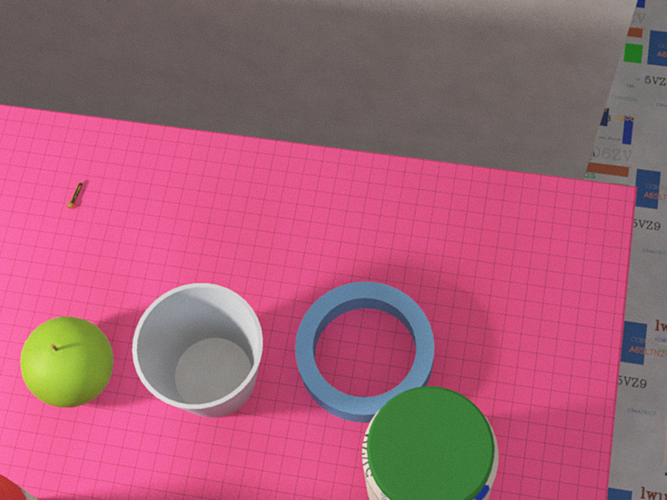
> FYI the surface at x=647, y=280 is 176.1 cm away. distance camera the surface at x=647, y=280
176.1 cm
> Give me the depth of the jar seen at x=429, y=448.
79.9 cm
